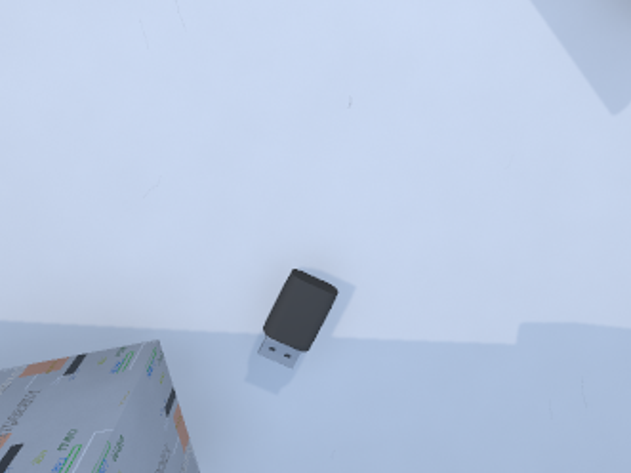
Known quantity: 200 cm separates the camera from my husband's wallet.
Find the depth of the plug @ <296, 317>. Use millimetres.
242 mm.
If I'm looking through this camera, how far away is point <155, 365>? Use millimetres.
244 mm.
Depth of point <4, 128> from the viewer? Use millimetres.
233 mm.
